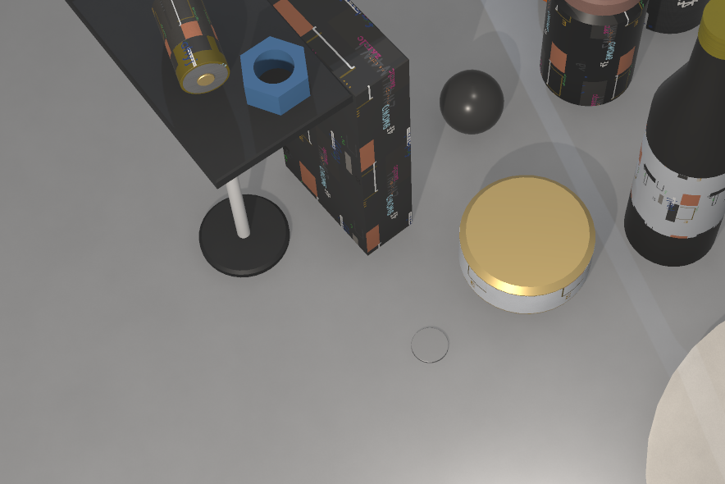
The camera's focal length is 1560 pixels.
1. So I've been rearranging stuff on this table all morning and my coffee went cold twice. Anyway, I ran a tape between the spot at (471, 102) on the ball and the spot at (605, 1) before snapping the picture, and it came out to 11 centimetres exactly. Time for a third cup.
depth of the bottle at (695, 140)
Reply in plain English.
Depth: 82.5 centimetres.
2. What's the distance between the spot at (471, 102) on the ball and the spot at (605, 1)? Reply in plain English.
Using the given value, 11 centimetres.
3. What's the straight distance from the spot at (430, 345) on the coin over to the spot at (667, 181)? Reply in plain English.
It comes to 17.4 centimetres.
